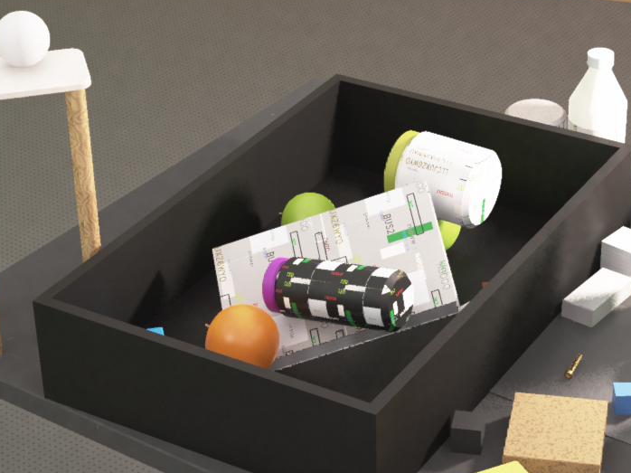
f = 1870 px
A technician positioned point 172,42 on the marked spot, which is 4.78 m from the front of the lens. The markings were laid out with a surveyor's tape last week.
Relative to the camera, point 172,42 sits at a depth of 4.78 m.
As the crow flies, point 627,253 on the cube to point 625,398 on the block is 0.26 m.
